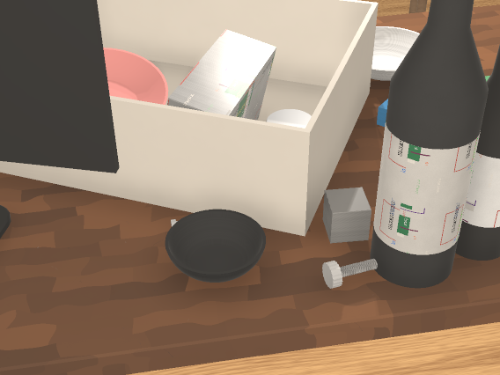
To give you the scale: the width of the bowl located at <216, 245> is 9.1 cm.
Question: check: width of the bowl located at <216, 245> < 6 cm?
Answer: no

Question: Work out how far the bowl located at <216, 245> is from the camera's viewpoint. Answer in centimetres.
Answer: approx. 75 cm

